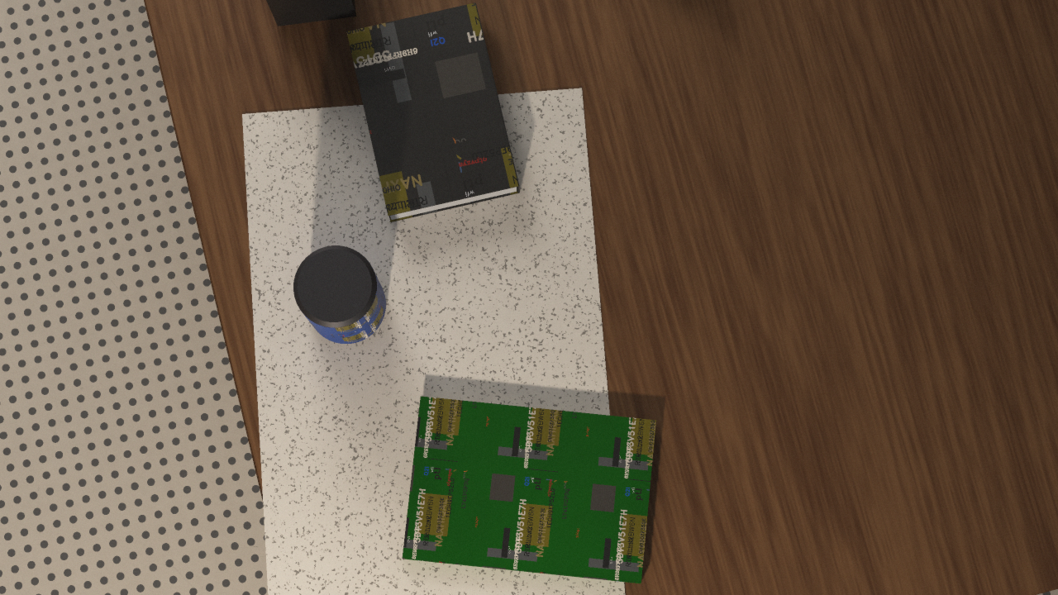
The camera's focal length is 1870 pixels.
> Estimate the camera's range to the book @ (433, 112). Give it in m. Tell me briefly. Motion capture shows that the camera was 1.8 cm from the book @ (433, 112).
I think there's been a mix-up: it looks like 1.76 m, not 1.8 cm.
